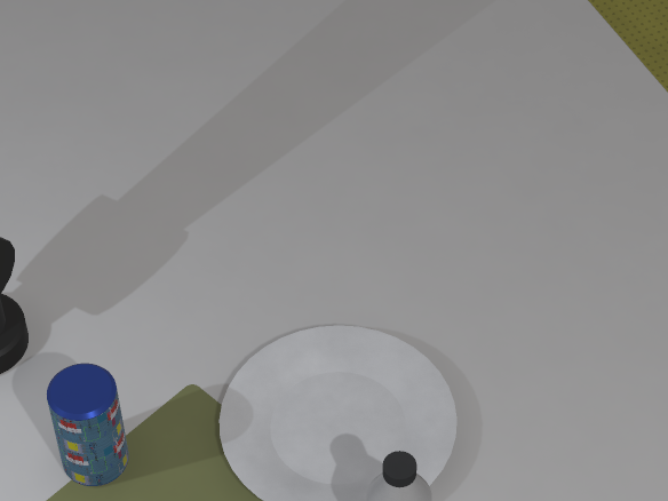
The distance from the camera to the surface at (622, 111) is 2.1 m.
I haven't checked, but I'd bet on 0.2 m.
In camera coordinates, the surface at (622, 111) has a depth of 2.1 m.
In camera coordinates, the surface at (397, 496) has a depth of 1.6 m.
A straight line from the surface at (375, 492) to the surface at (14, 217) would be 0.6 m long.
